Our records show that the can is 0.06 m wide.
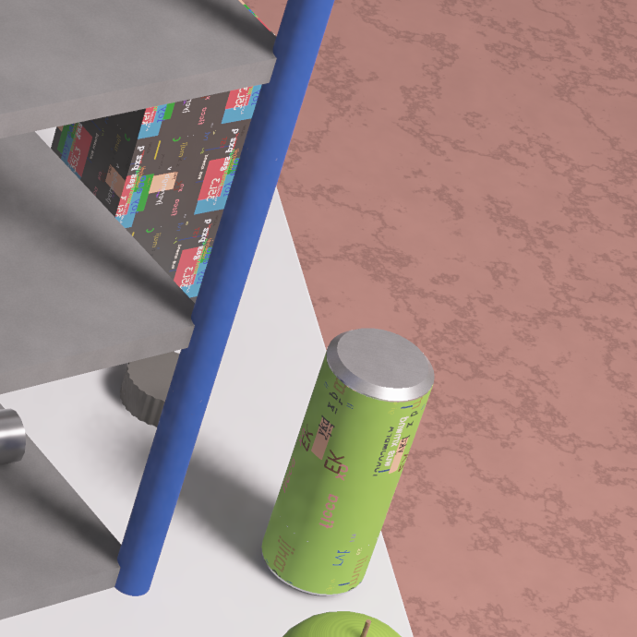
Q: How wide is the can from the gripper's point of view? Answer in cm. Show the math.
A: Physical size = 6.0 cm (from the question)
There's nothing to calculate: the width is 6.0 cm.
